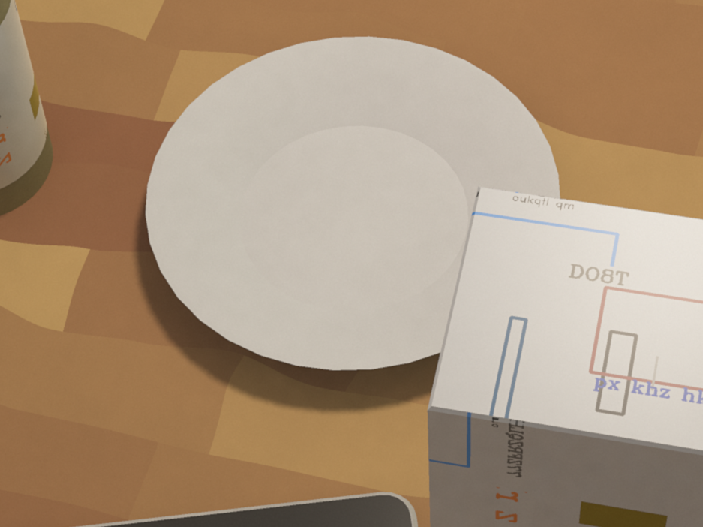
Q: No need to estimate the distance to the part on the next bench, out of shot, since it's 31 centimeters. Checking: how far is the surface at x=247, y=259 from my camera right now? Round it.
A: 76 centimeters
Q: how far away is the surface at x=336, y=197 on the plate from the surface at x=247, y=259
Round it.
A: 4 centimeters
